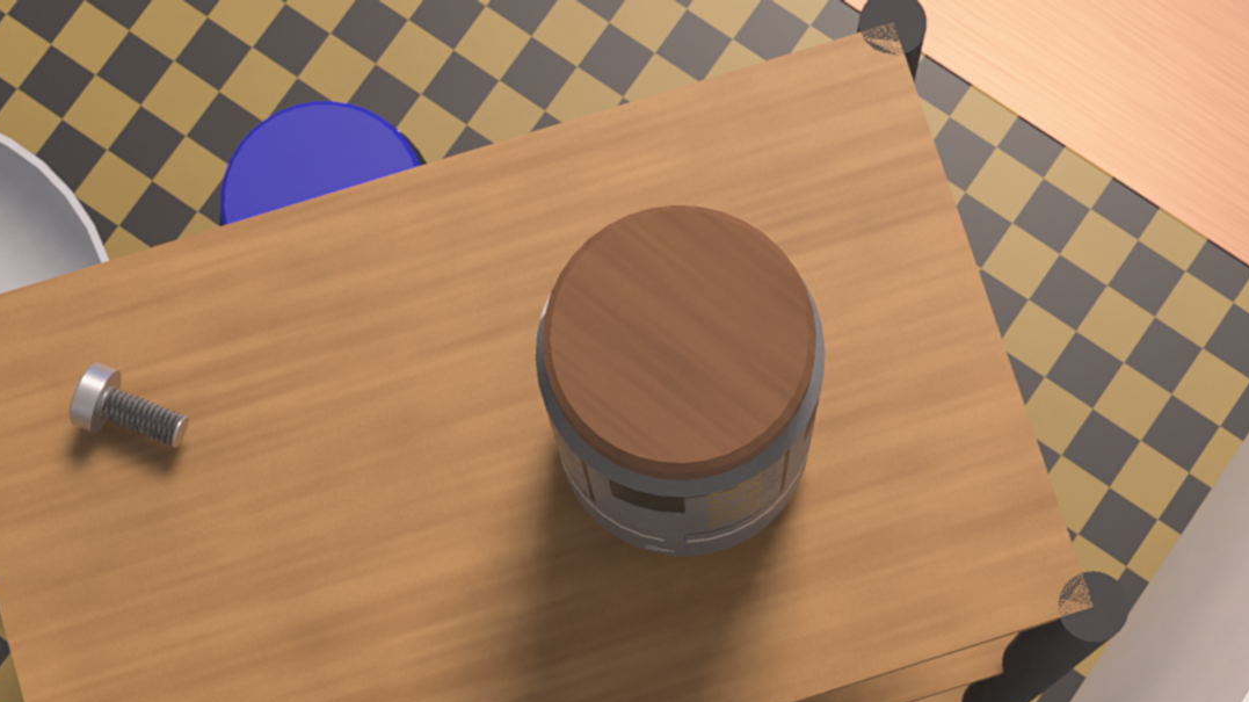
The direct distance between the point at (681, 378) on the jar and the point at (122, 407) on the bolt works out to 20 centimeters.
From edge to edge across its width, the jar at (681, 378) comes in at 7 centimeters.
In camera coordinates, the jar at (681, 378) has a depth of 65 centimeters.
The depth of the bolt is 76 centimeters.
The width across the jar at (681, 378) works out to 7 centimeters.
